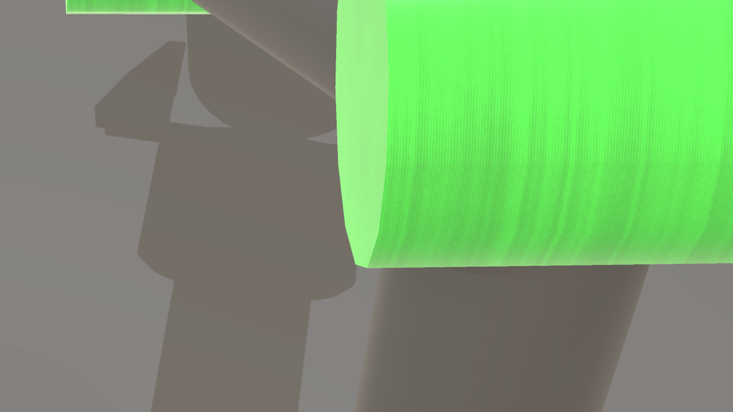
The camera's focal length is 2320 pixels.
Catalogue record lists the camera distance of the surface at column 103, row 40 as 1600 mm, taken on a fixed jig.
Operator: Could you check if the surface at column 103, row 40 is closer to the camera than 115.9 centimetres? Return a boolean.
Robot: false
